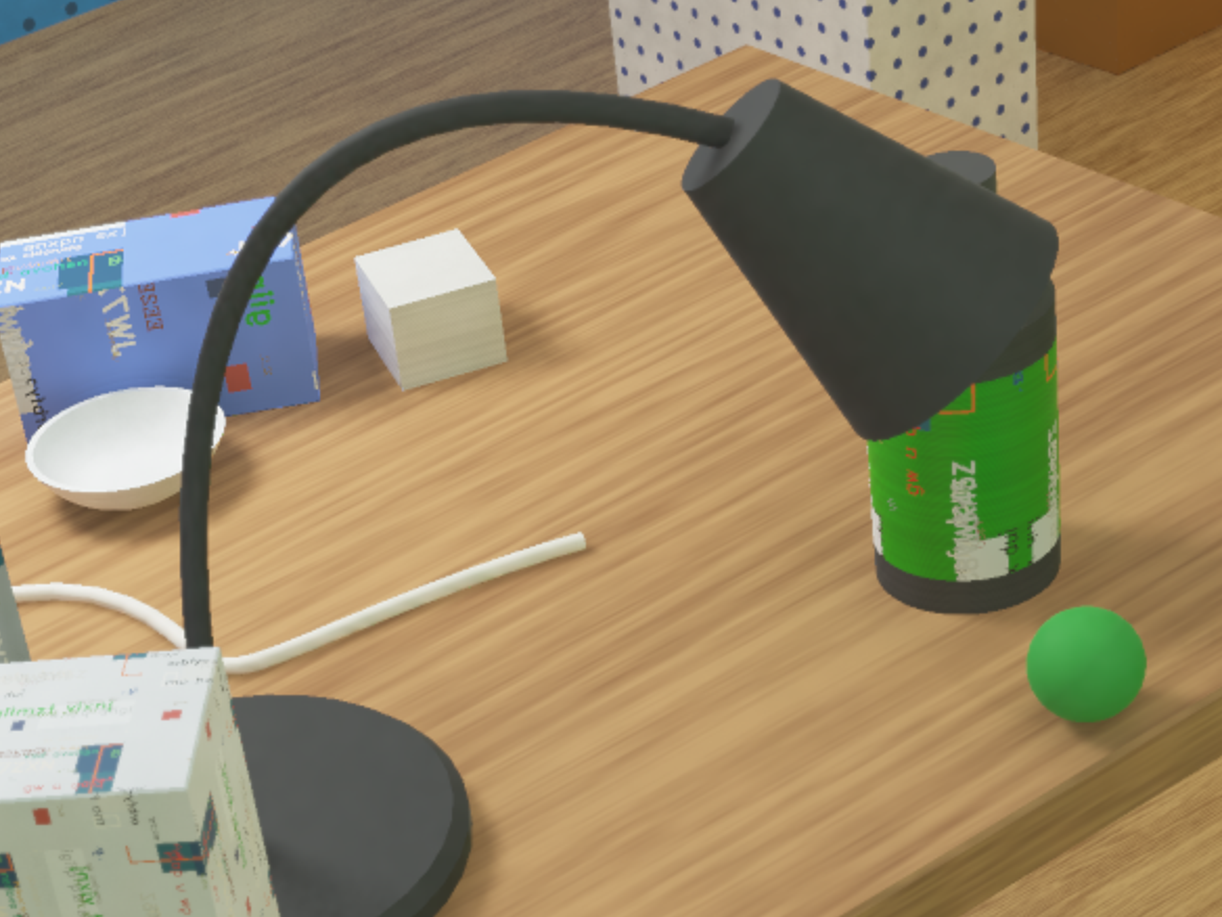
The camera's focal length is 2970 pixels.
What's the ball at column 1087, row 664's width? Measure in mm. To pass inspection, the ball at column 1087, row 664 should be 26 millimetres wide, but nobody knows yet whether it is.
Approximately 39 millimetres.
